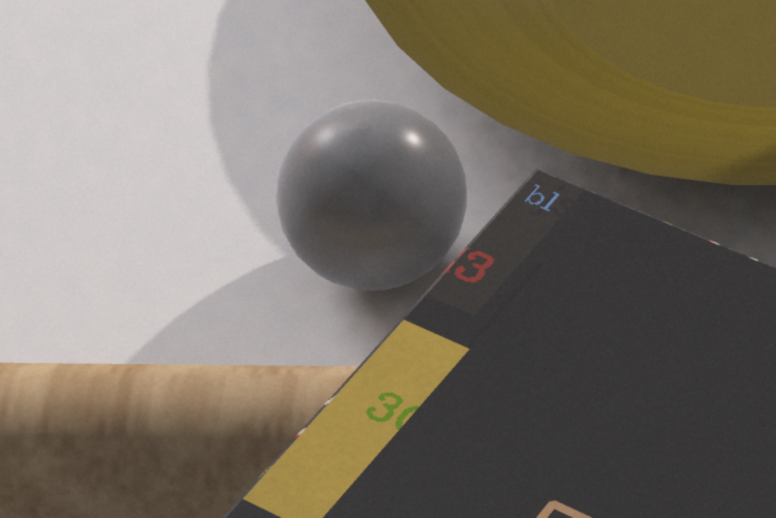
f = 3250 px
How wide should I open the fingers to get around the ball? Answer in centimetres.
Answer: 3 centimeters
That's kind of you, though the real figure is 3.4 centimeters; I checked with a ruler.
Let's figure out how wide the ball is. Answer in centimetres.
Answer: 3.4 centimeters
